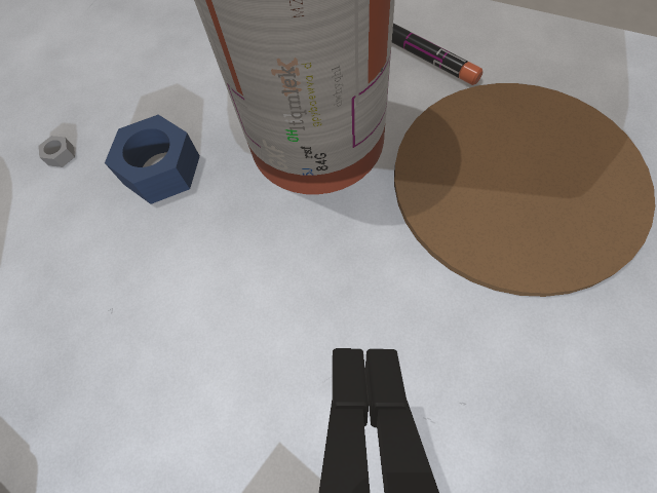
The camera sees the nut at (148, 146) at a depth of 19.9 centimetres.
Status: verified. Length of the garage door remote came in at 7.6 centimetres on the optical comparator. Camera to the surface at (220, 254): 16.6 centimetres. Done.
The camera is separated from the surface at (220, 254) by 16.6 centimetres.
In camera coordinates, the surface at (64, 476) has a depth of 13.6 centimetres.
